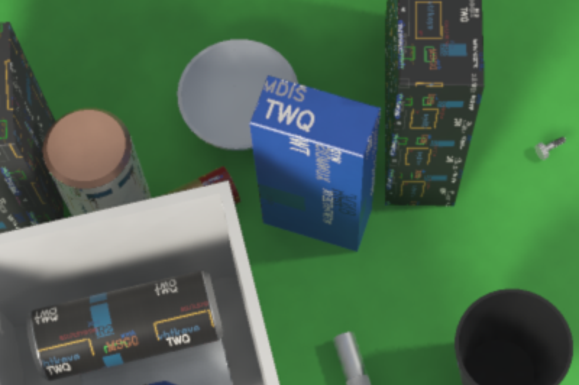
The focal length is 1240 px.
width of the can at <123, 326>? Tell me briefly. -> Width-wise, the can at <123, 326> comes in at 5 cm.
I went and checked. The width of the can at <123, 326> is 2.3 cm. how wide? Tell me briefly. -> Measured across, the can at <123, 326> comes to 2.3 cm.
